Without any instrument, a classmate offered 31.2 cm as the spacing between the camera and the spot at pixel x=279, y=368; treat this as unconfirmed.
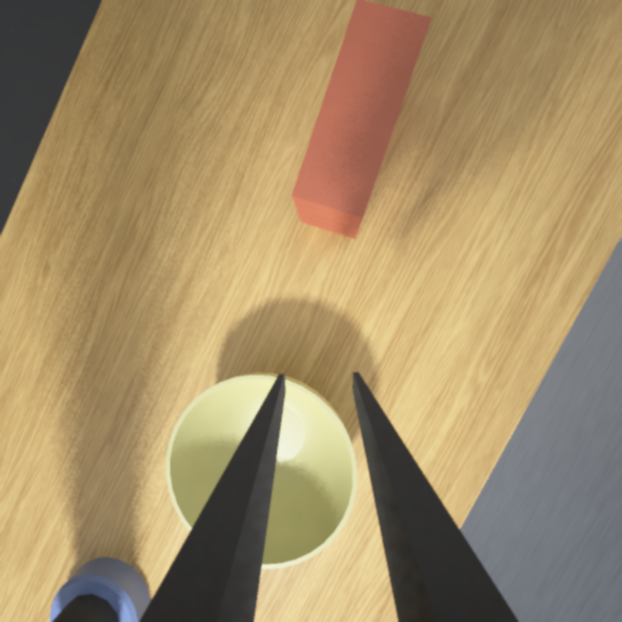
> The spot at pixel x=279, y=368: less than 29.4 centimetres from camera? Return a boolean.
True
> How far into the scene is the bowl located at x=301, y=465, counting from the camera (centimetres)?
23.8
